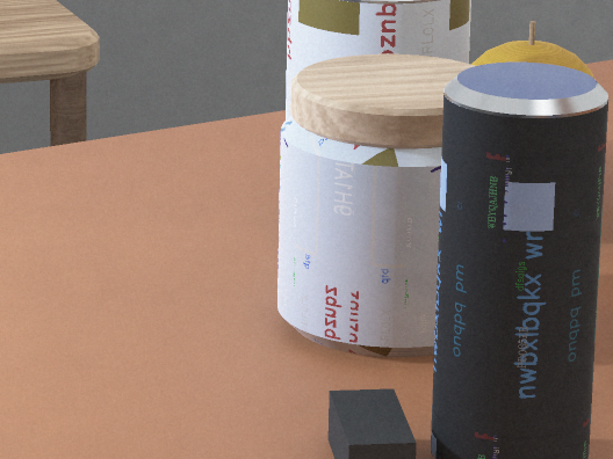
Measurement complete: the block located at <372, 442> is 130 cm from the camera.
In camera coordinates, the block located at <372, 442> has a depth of 130 cm.
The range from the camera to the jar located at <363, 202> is 143.7 cm.
